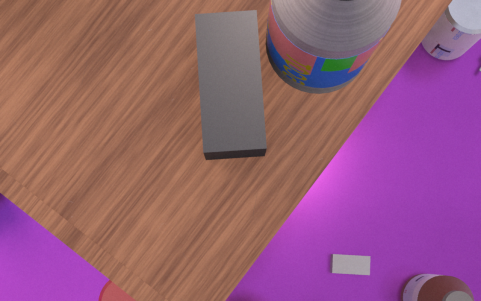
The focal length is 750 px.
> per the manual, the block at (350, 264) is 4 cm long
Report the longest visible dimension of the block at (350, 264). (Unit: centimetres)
4 cm.
